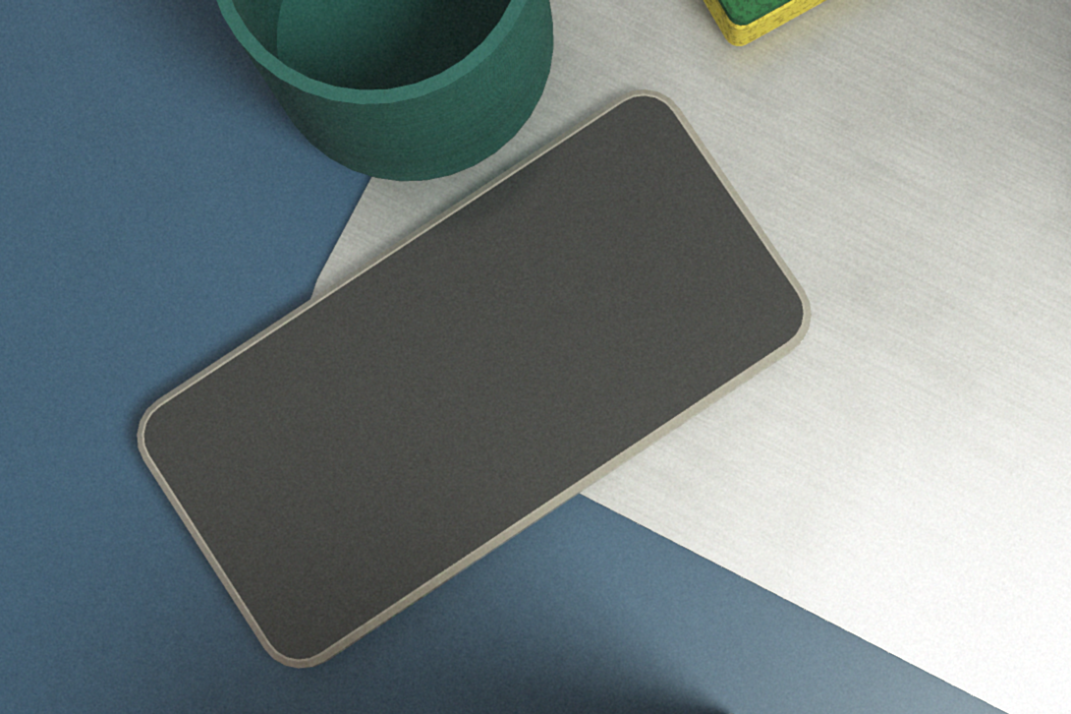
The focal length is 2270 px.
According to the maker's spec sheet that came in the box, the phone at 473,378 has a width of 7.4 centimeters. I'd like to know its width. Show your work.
Physical size ≈ 7.4 cm (as stated)
No estimate is needed, so the answer is 7.4 cm.
